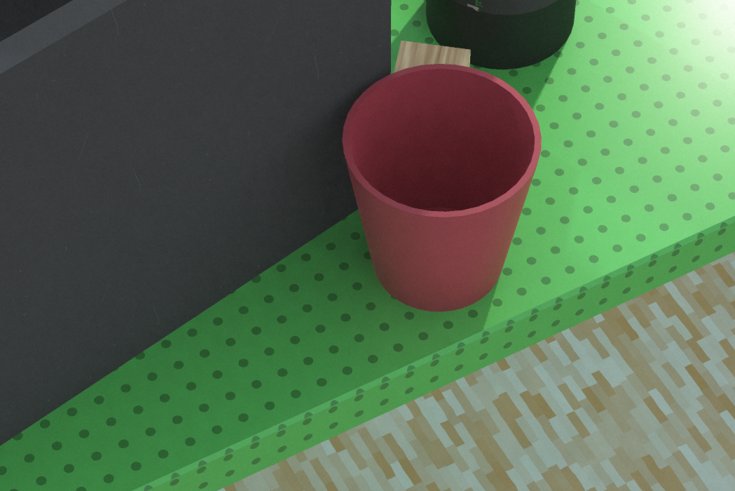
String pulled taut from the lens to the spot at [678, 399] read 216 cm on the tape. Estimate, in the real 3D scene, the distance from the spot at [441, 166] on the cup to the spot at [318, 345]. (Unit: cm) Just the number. 11.8
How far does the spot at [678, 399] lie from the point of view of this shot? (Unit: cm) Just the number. 216
